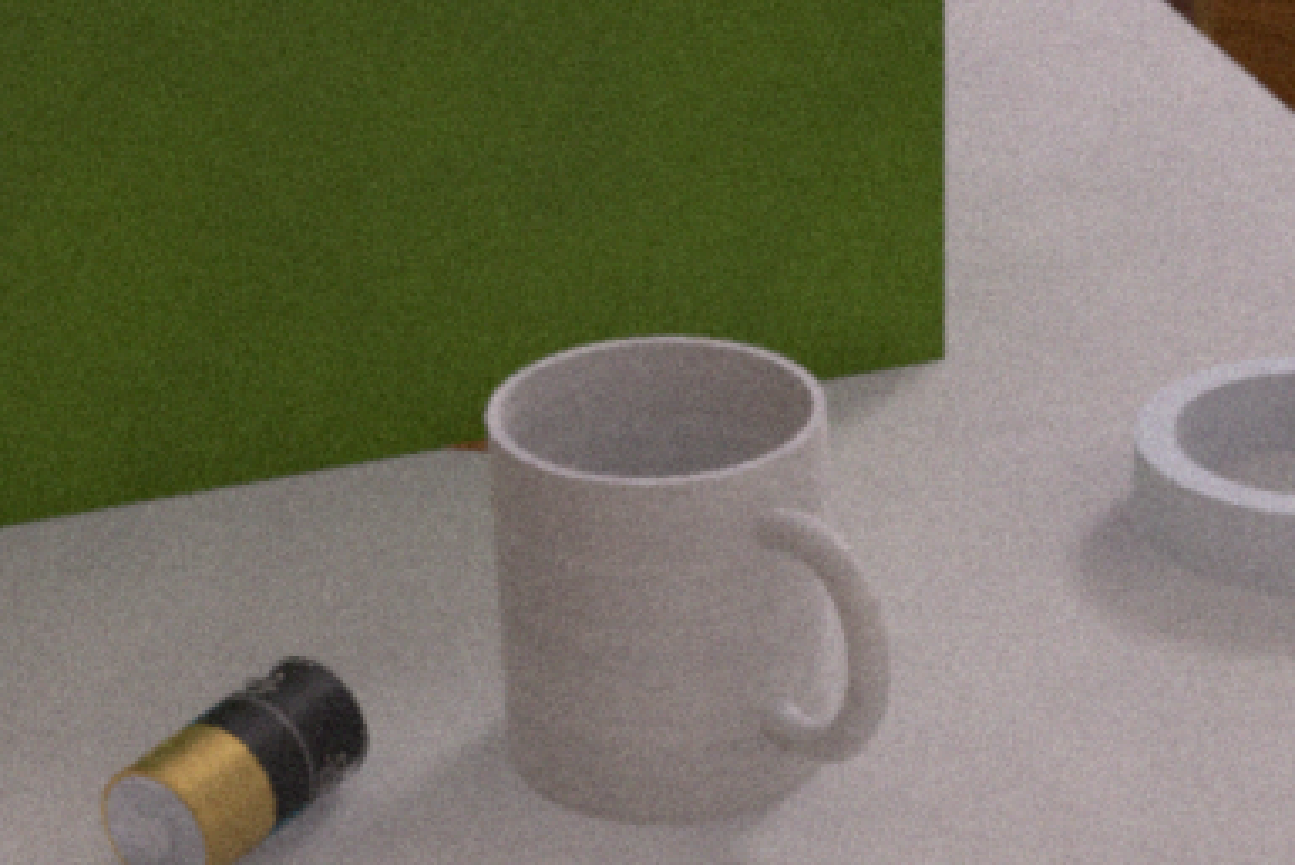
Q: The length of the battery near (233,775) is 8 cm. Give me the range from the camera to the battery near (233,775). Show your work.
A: True size ~ 8.0 cm (as stated)
Edges: (123, 857), (347, 690)
Apparent size = sqrt((347 - 123)**2 + (857 - 690)**2) = 279 px
Focal length ~ 3800 px
Depth = focal length * true size / apparent size = 3800 * 8.0 / 279 = 109.0 cm
